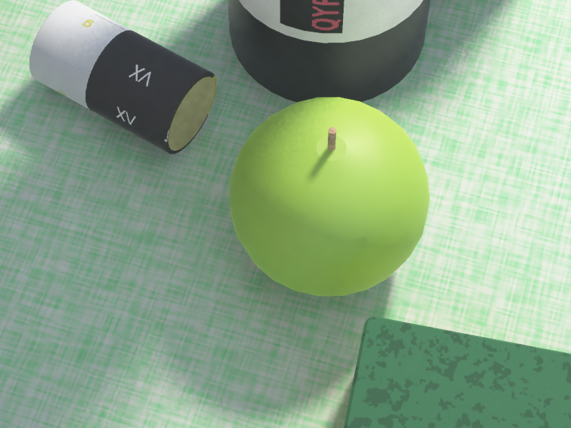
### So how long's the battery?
2.7 inches

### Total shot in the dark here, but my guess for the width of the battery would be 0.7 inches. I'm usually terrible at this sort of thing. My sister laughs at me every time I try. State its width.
1.3 inches

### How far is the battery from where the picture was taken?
19.2 inches

